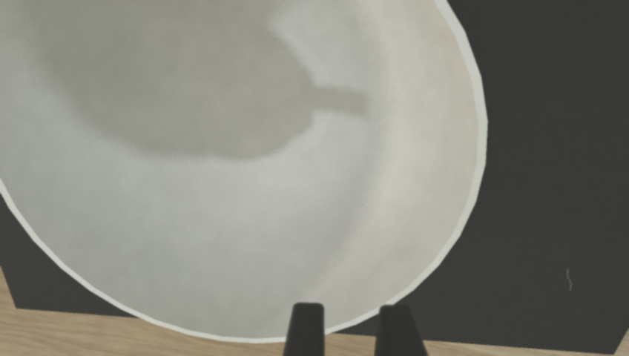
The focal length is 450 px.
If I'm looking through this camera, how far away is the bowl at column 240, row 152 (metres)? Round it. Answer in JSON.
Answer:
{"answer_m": 0.24}
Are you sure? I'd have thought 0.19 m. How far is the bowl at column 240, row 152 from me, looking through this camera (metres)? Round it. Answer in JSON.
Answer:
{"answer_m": 0.24}
